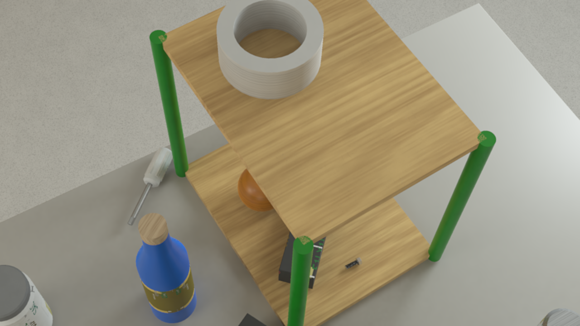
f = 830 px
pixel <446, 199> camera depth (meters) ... 1.157
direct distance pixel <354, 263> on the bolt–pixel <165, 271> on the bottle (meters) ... 0.275
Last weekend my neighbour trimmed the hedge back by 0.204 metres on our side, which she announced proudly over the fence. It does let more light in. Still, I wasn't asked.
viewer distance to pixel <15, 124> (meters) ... 2.297
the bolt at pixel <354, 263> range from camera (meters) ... 1.087
